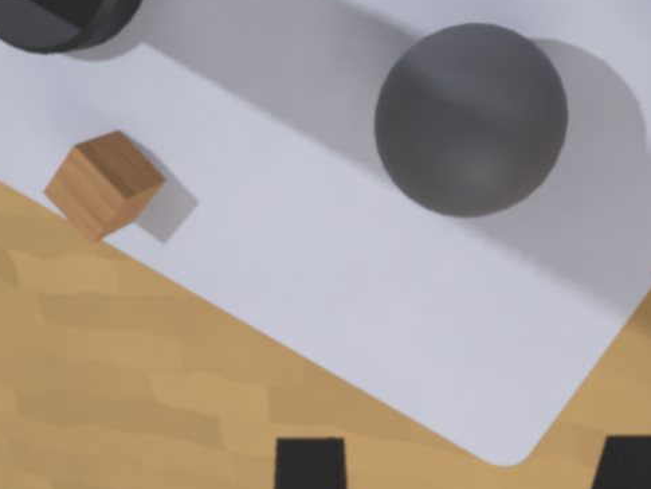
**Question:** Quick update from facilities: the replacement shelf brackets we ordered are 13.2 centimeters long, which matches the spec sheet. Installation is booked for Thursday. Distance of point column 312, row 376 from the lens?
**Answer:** Approximately 31.2 centimeters.

